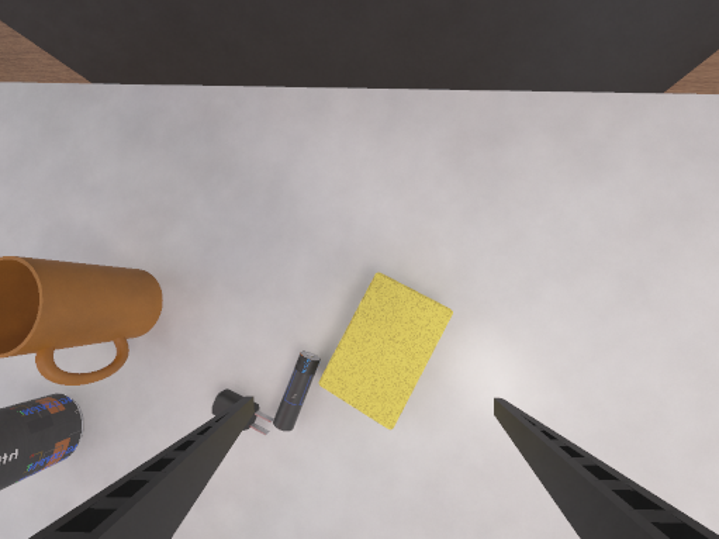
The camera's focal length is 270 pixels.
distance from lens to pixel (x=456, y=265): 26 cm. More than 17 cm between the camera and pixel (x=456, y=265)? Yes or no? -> Yes
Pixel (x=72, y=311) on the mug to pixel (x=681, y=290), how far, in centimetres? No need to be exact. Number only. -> 50
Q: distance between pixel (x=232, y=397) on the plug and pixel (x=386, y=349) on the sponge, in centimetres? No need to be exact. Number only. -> 16
